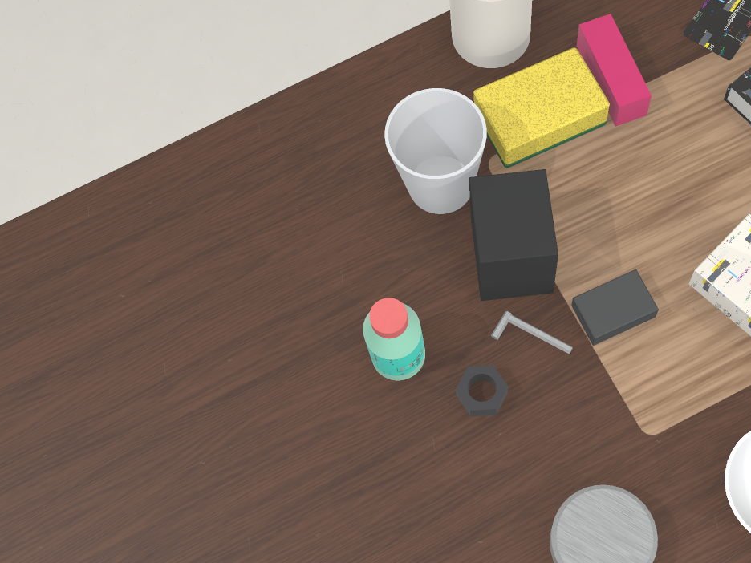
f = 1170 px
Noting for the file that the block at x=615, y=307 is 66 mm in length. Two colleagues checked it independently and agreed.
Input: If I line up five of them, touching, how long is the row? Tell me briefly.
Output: That would be 330 mm.
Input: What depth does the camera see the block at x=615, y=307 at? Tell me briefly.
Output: 1015 mm from the camera.
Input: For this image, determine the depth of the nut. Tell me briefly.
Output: Depth: 1004 mm.
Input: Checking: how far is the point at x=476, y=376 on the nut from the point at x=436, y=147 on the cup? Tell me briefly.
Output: Straight line: 222 mm.
